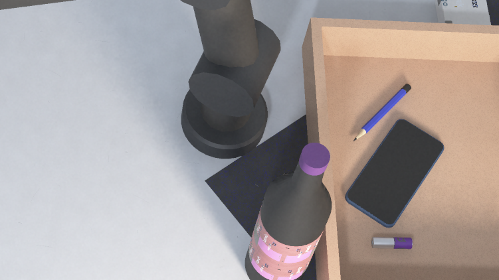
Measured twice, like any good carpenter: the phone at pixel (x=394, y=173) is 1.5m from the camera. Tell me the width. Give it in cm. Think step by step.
Depth = 150.0 cm, as given
Edge pixels: (371, 157), (418, 188)
Size in the image = √((418 − 371)² + (188 − 157)²) = 56 px
Focal length ≈ 1170 px
Physical size = depth × size in the image / focal length = 150.0 × 56 / 1170 = 7.2 cm
